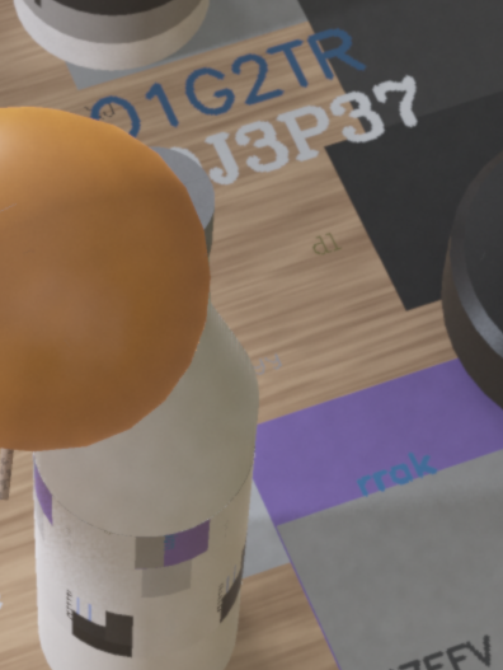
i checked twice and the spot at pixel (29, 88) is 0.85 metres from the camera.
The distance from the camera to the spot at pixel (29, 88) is 0.85 metres.
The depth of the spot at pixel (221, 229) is 0.83 metres.
